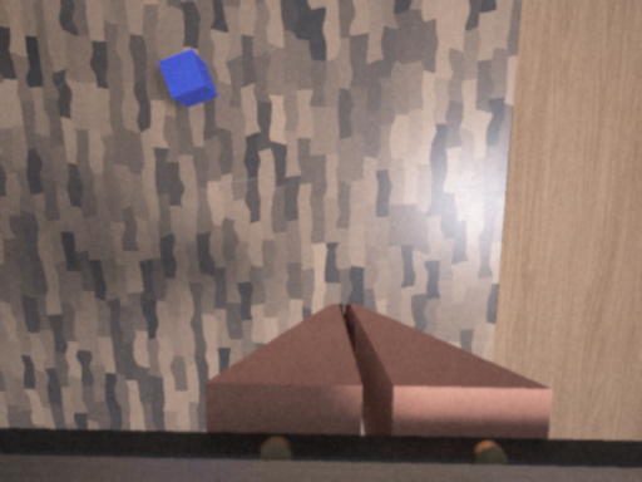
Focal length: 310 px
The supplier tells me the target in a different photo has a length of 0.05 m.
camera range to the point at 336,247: 0.25 m
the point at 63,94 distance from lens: 0.24 m
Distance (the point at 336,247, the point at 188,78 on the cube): 0.16 m
